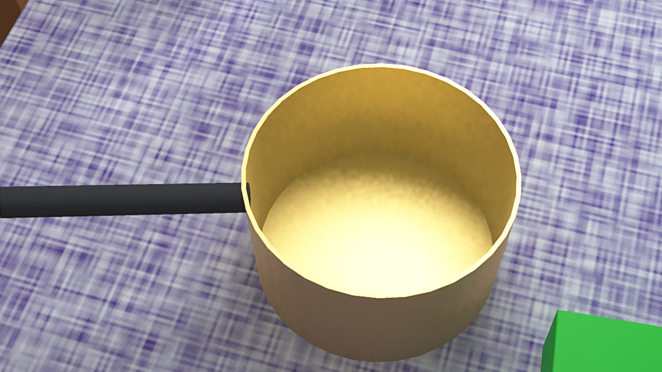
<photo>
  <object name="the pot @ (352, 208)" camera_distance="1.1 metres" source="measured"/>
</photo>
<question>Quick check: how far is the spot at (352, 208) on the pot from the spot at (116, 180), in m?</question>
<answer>Straight line: 0.256 metres.</answer>
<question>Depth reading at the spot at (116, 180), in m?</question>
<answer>1.127 metres from the camera.</answer>
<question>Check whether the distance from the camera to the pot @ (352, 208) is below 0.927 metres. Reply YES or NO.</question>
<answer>NO.</answer>
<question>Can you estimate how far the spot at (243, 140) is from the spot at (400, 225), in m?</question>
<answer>Straight line: 0.202 metres.</answer>
